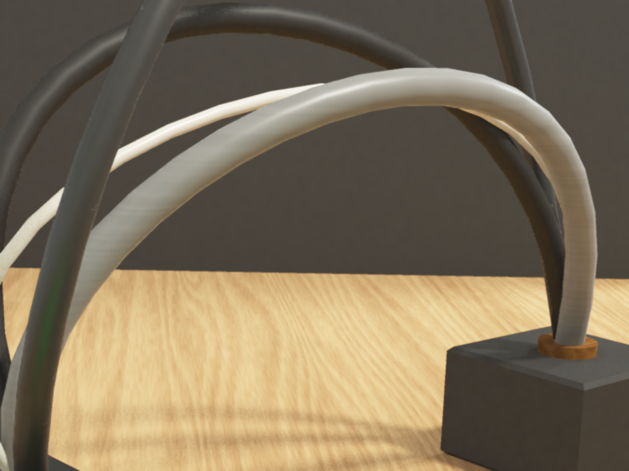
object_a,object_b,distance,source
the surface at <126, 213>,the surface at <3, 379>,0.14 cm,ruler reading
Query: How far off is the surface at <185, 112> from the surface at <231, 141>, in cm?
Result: 52.1 cm
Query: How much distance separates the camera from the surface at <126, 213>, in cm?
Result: 40.7 cm
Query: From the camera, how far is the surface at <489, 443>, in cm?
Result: 57.7 cm
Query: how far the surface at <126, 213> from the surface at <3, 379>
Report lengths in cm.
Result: Roughly 6.2 cm. The 0.14 cm figure must have the wrong number or unit.
